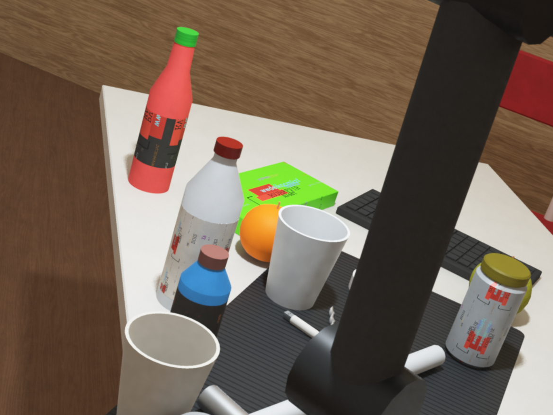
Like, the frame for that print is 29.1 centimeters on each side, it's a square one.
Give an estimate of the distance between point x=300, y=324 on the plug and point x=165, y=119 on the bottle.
approximately 36.1 centimeters

